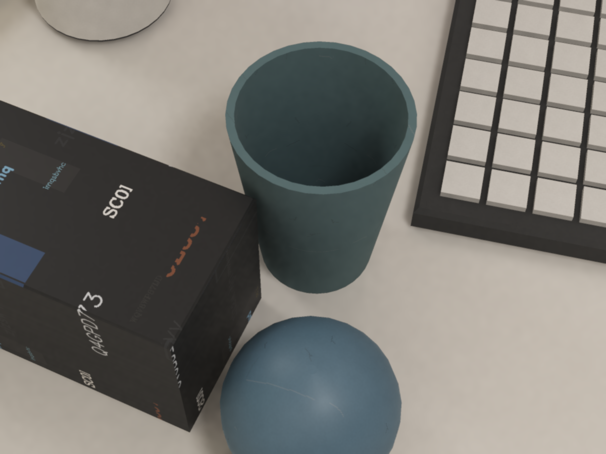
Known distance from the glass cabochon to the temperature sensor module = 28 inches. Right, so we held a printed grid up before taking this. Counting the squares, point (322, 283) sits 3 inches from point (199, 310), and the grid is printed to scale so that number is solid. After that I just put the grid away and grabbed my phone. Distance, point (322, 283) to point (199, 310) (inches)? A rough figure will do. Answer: 3
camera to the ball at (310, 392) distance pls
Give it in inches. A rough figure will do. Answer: 12
